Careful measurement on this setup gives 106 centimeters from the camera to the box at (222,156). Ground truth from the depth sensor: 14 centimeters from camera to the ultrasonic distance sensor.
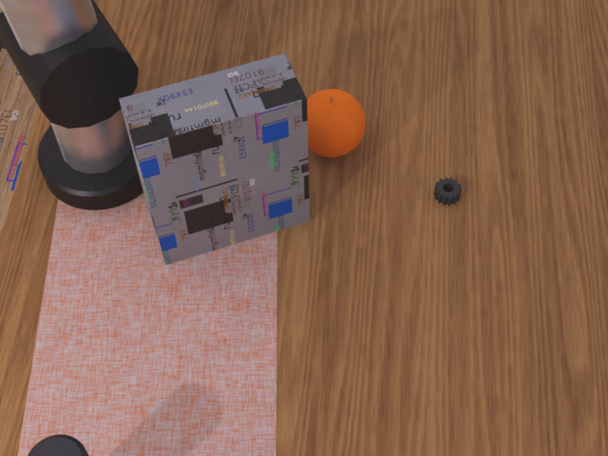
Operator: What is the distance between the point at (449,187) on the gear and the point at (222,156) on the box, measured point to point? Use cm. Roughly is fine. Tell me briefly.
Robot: 33 centimeters
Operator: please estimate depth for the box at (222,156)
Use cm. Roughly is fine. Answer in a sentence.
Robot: The camera is 106 centimeters from the box at (222,156).
